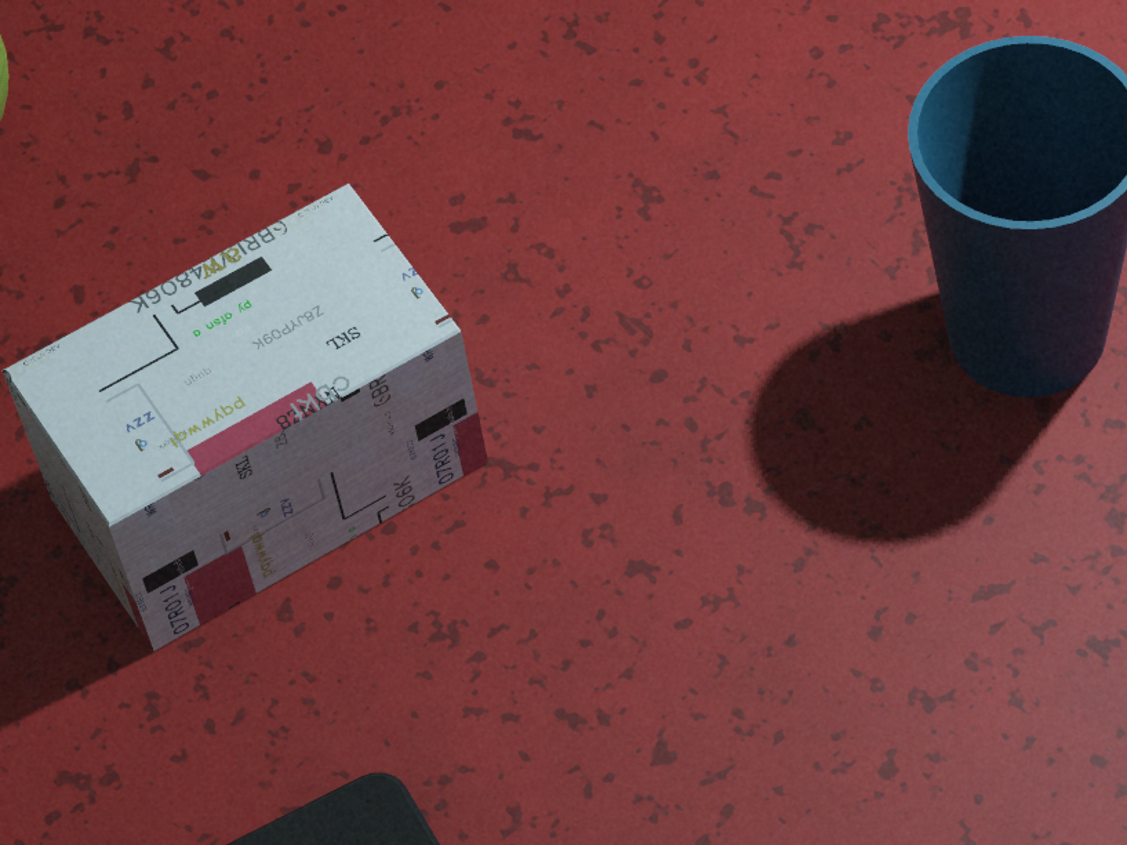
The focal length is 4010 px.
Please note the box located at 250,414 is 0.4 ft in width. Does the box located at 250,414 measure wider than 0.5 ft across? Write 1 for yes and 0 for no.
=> 0
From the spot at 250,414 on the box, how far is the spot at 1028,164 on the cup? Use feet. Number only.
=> 0.8
